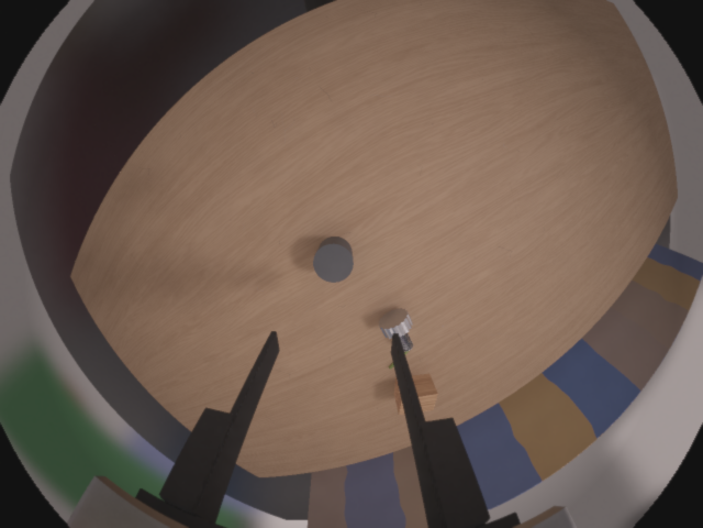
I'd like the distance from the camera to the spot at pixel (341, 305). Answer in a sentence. The spot at pixel (341, 305) has a depth from the camera of 11.4 in.
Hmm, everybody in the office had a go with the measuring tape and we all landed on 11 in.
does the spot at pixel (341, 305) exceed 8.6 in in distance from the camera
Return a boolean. True
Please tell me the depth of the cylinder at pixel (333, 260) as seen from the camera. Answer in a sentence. Seen from the camera, the cylinder at pixel (333, 260) lies at a depth of 8.8 in.
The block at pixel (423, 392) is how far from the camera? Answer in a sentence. The camera is separated from the block at pixel (423, 392) by 11.1 in.
